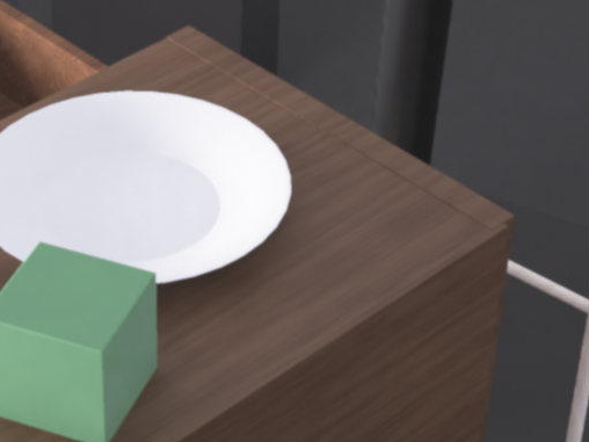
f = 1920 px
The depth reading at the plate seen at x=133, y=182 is 100.7 centimeters.
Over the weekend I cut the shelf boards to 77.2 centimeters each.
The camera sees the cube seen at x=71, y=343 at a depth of 82.5 centimeters.
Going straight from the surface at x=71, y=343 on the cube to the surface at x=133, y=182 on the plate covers 19.7 centimeters.
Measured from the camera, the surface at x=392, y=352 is 96.9 centimeters away.
